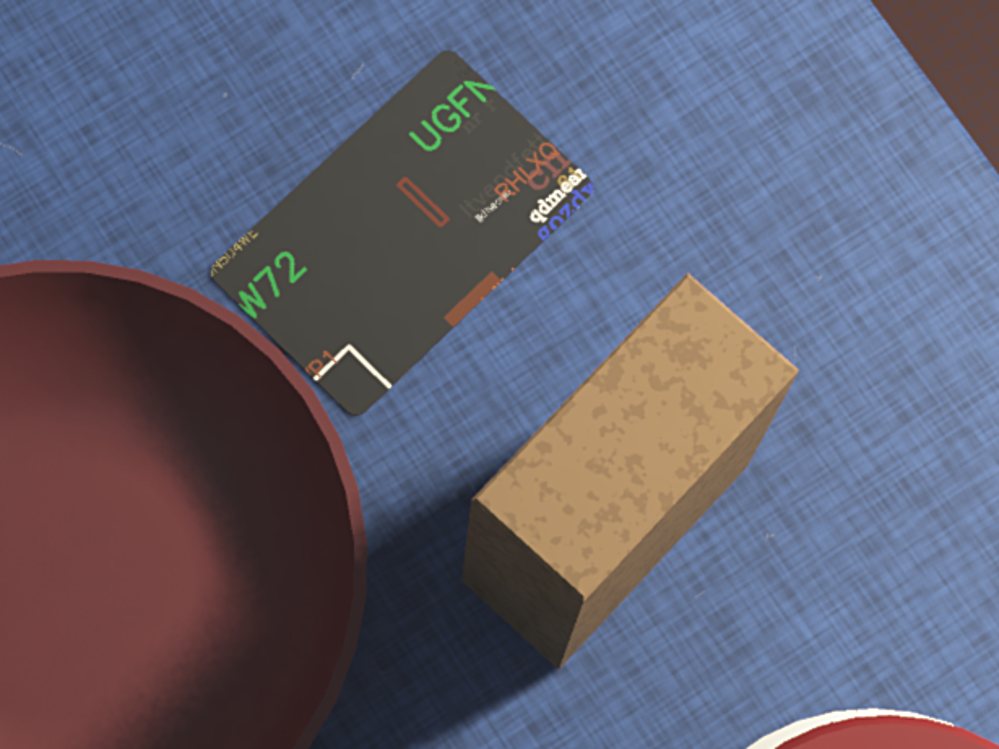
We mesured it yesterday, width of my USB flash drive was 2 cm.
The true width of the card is 5 cm.
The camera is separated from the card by 71 cm.
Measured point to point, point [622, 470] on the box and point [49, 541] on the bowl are 16 cm apart.
